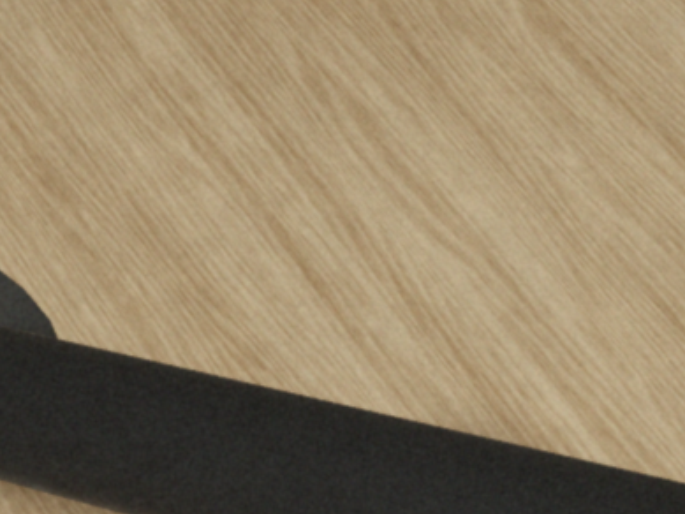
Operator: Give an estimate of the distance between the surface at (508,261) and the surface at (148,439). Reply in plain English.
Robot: Roughly 62.1 cm.
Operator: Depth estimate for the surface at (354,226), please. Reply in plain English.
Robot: Approximately 156.9 cm.
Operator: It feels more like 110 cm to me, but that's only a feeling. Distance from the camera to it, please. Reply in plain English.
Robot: 156.9 cm, roughly.
